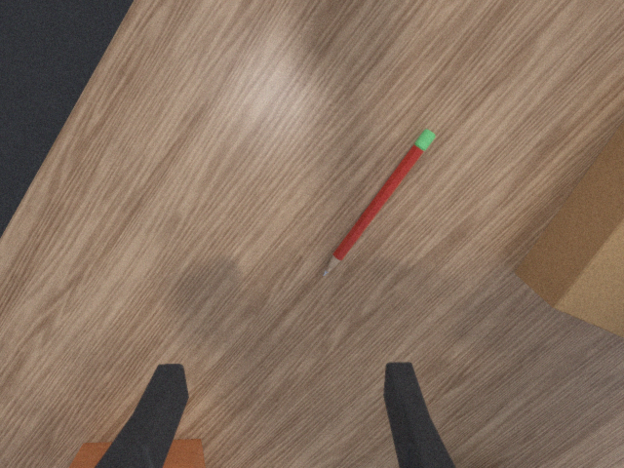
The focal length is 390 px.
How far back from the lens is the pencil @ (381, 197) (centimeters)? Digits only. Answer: 22.1
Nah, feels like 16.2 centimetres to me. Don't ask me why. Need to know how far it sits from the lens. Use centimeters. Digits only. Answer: 22.1
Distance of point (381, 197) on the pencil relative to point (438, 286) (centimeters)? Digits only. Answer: 7.6
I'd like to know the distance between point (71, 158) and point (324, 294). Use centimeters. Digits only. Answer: 16.6
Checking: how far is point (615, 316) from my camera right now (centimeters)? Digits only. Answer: 21.4
